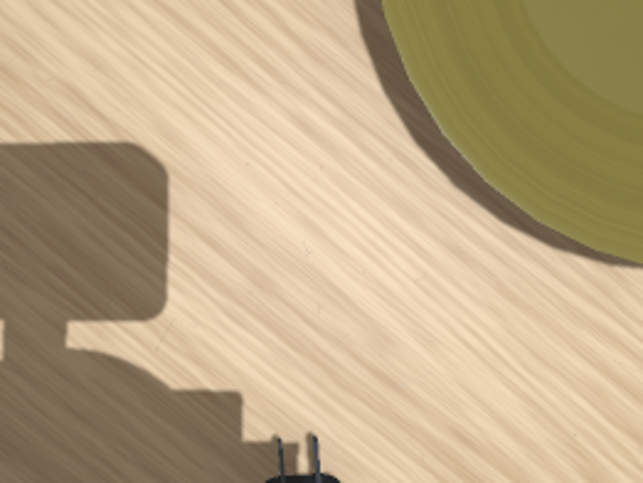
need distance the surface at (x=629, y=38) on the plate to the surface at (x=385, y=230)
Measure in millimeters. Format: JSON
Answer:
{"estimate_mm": 98}
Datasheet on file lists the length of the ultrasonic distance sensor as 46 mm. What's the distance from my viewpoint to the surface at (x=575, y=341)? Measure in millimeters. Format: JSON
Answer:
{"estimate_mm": 233}
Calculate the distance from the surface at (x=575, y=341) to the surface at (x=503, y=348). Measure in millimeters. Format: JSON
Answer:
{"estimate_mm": 25}
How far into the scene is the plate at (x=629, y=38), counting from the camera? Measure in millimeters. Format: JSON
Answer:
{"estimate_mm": 227}
